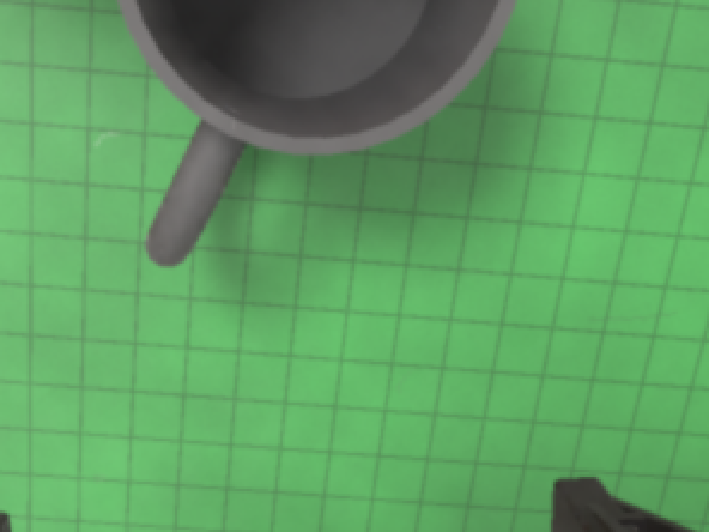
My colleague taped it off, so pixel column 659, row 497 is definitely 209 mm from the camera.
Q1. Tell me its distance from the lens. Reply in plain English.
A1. 209 mm.

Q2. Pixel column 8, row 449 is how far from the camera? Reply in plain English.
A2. The depth is 191 mm.

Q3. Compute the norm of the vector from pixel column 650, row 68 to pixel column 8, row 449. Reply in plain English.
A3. 147 mm

